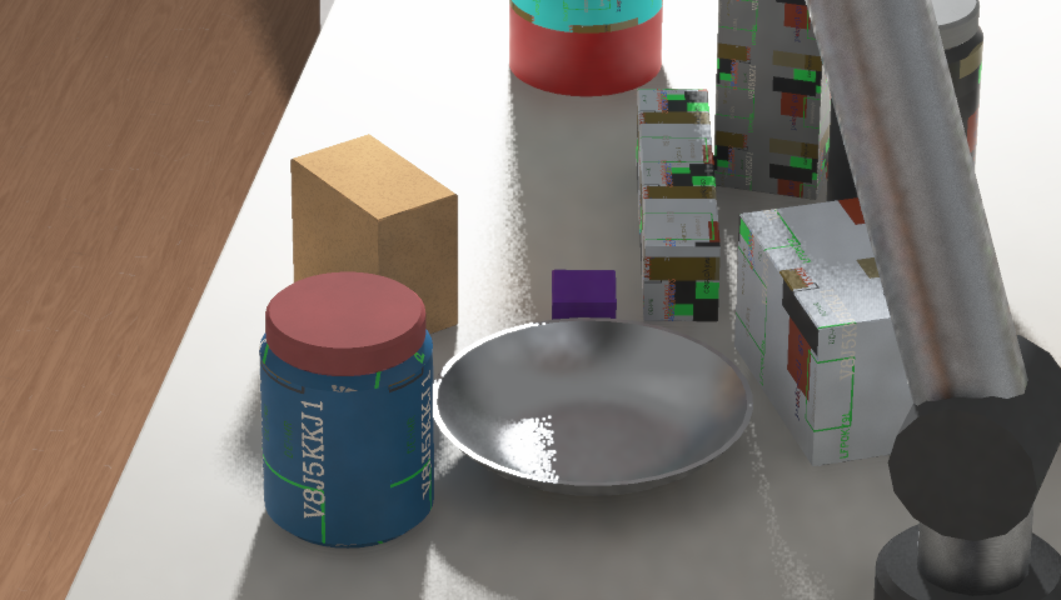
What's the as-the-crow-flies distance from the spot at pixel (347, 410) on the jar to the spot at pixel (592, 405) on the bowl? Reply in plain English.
The straight-line distance between the spot at pixel (347, 410) on the jar and the spot at pixel (592, 405) on the bowl is 0.19 meters.
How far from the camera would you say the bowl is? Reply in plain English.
The z-distance from the camera to the bowl is 2.03 meters.
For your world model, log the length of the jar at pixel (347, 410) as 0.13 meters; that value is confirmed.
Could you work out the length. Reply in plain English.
The overall length of the jar at pixel (347, 410) works out to 0.13 meters.
